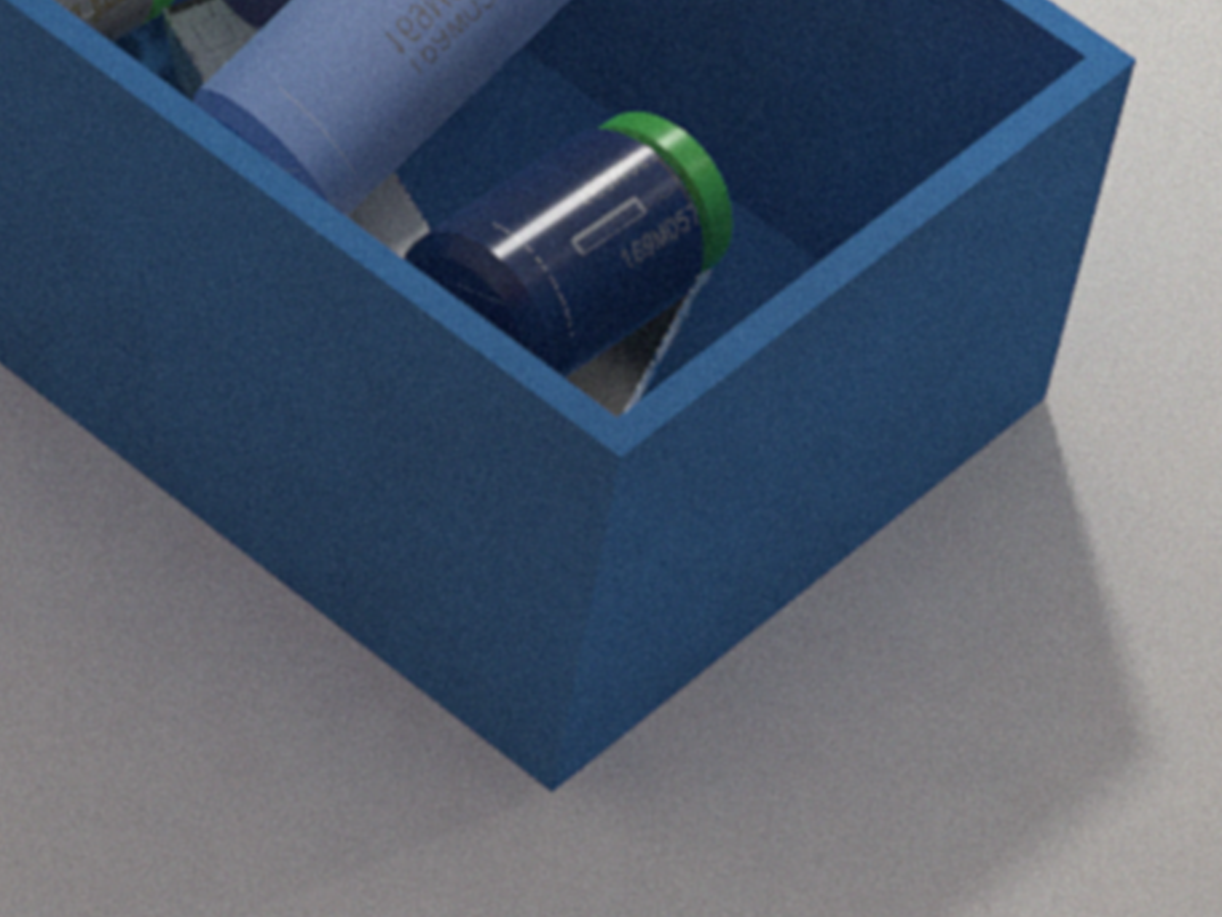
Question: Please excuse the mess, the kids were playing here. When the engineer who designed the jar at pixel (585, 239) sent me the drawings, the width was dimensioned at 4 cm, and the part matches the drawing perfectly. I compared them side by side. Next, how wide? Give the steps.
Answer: Physical size ≈ 4.0 cm (as stated)
So the width is 4.0 cm.
